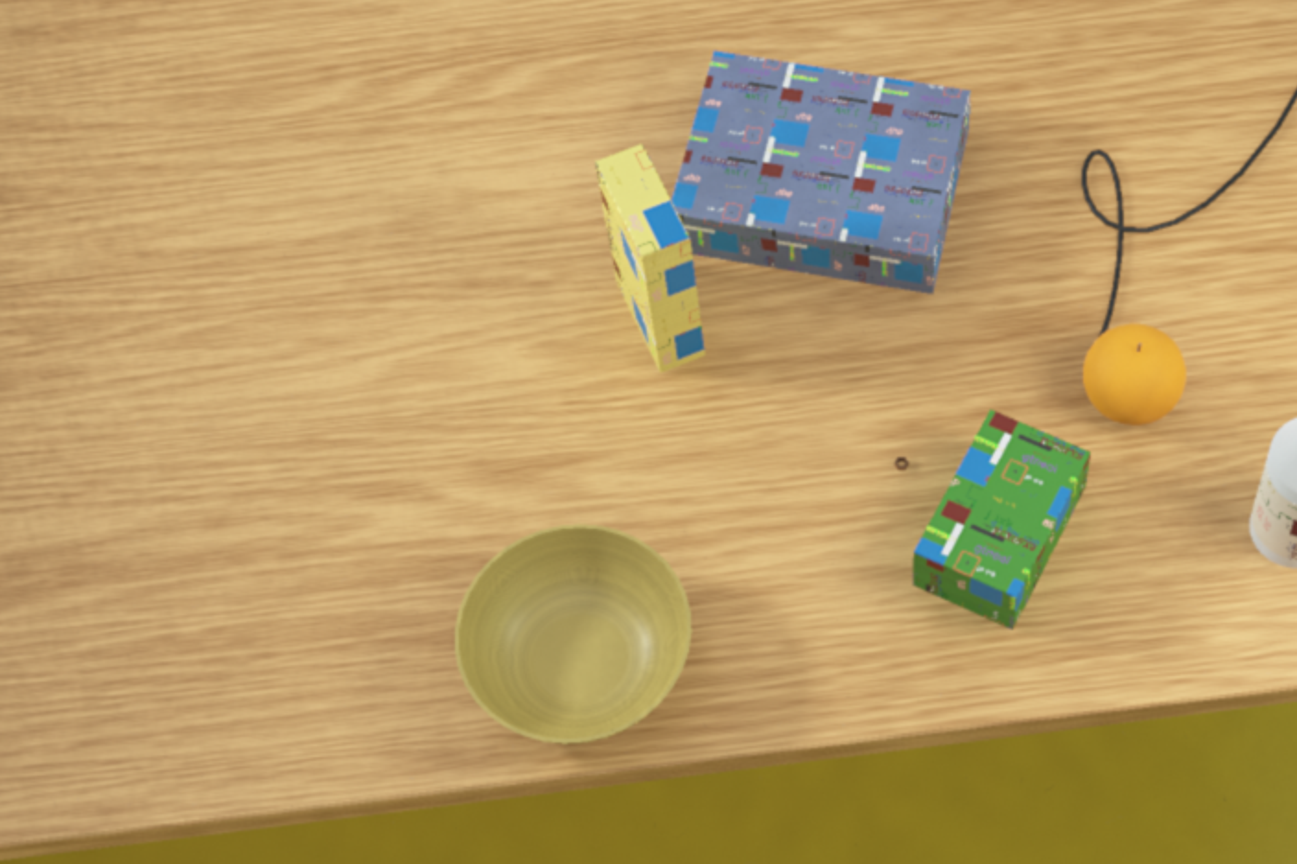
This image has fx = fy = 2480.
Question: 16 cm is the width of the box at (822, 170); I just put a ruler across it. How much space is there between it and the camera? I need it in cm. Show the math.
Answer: Physical size = 16.0 cm (from the question)
Edges: (686, 148), (953, 192)
Size in pixels = sqrt((953 - 686)^2 + (192 - 148)^2) = 271 px
Depth = focal length * physical size / size in pixels = 2480 * 16.0 / 271 = 146.4 cm
